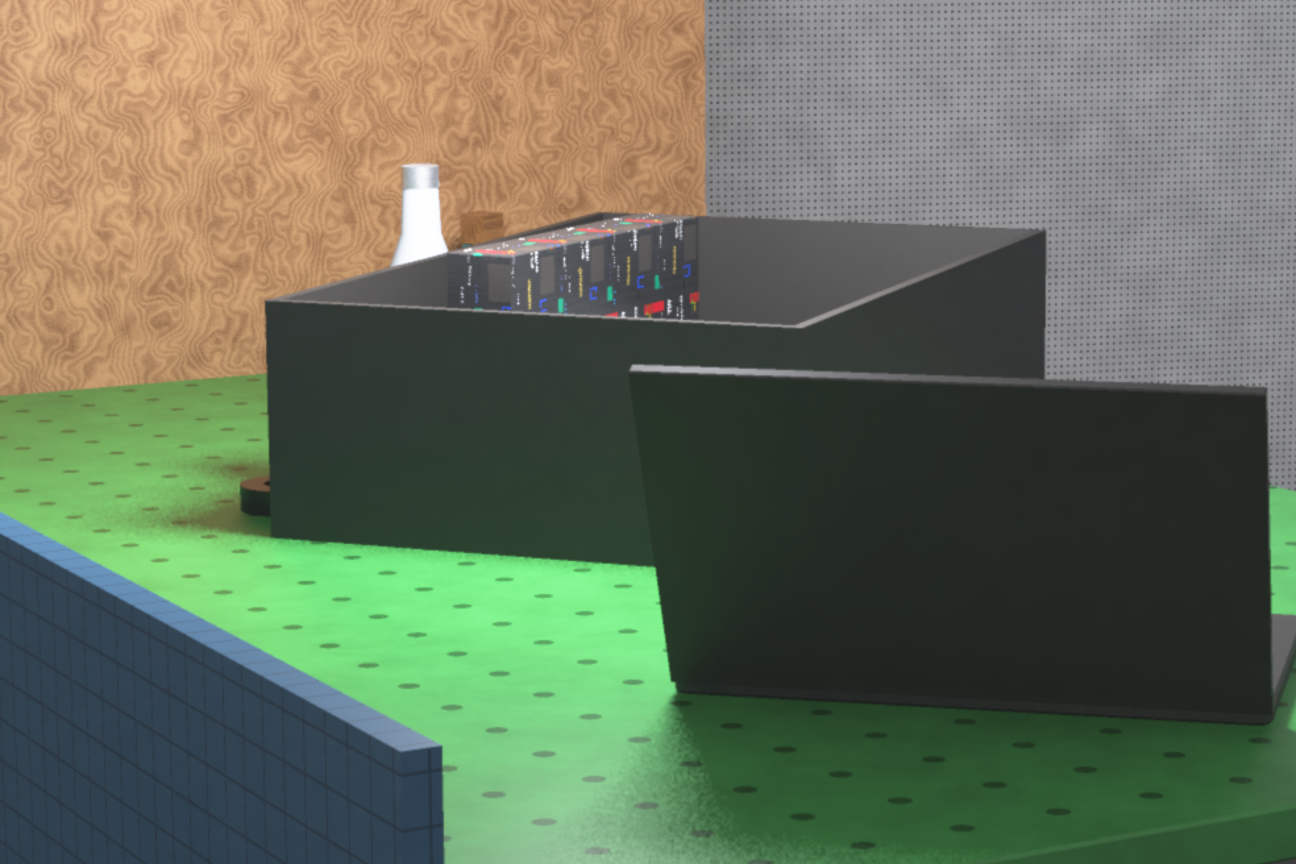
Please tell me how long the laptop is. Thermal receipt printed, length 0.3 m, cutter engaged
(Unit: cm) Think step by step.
Depth ~ 193.7 cm
Edges: (650, 534), (1270, 556)
Apparent size = sqrt((1270 - 650)**2 + (556 - 534)**2) = 620 px
Focal length ~ 3490 px
Actual size = depth * apparent size / focal length = 193.7 * 620 / 3490 = 34.4 cm
